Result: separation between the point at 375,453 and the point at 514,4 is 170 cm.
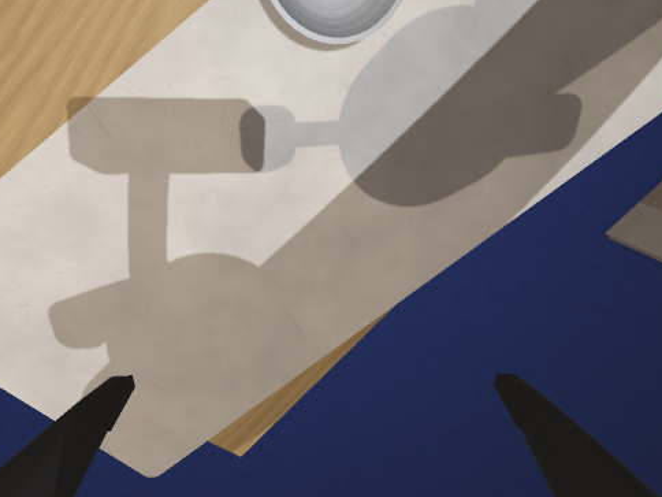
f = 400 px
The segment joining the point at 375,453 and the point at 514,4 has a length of 170 cm.
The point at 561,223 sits 137 cm from the camera.
